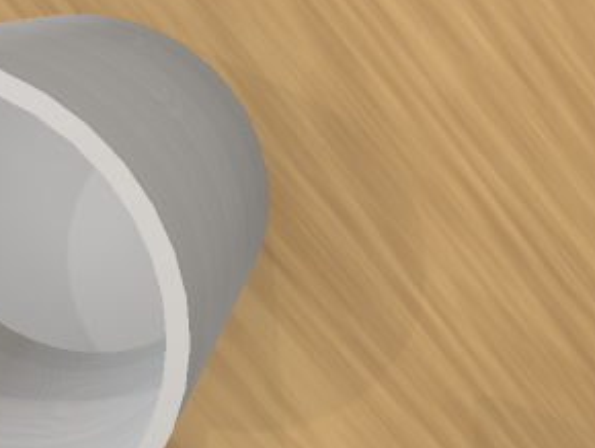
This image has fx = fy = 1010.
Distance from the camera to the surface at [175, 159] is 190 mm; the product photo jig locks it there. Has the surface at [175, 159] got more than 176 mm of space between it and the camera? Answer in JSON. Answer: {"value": true}
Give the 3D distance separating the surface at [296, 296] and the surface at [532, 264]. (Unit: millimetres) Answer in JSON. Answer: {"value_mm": 64}
